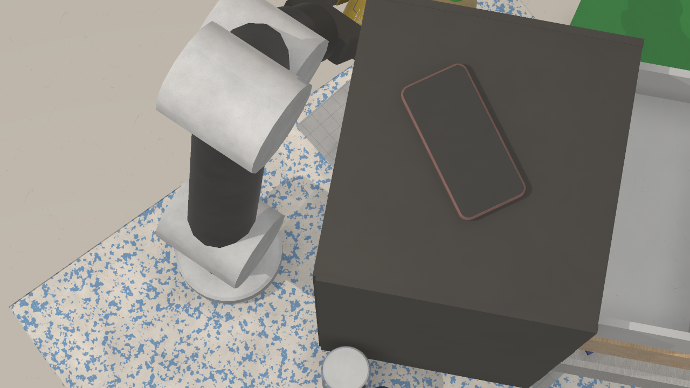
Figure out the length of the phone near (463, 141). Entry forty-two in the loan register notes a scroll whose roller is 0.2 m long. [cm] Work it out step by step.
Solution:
Distance from the camera: about 167.9 cm
Edges: (430, 74), (496, 208)
Size in pixels = sqrt((496 - 430)^2 + (208 - 74)^2) = 149 px
Focal length: about 1700 px
Actual size = distance from the camera * size in pixels / focal length = 167.9 * 149 / 1700 = 14.7 cm
